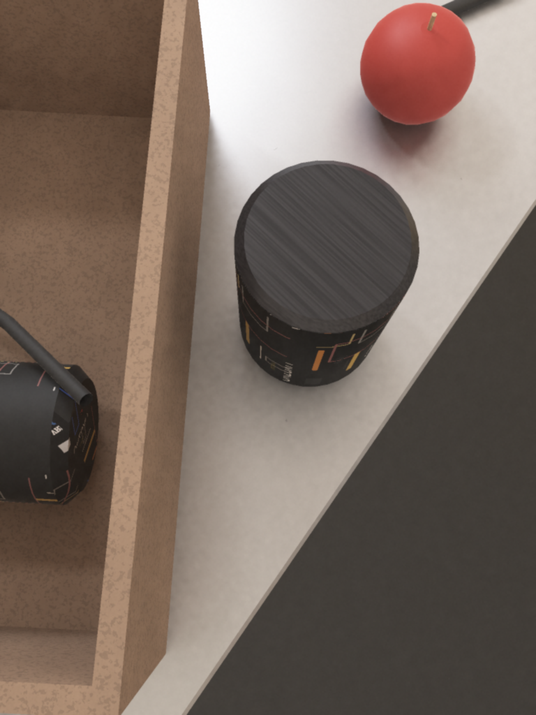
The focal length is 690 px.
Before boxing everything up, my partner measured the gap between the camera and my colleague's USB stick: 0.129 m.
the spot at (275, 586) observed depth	1.143 m
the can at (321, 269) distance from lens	0.267 m
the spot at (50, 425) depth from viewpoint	0.292 m
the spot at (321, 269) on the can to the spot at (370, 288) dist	0.02 m
